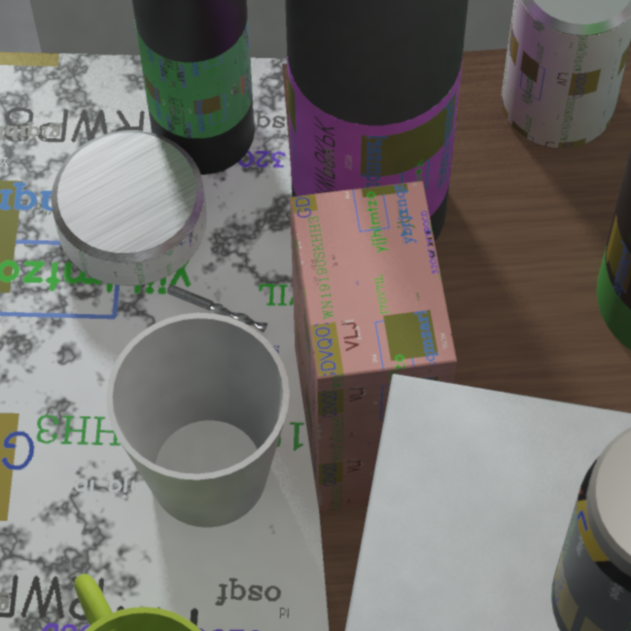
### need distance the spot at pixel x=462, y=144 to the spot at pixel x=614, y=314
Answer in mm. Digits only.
144

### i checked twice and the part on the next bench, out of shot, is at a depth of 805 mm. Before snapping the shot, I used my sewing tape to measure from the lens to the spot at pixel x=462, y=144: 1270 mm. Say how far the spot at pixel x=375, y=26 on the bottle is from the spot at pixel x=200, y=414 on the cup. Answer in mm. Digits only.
285

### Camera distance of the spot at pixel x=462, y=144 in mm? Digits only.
1270

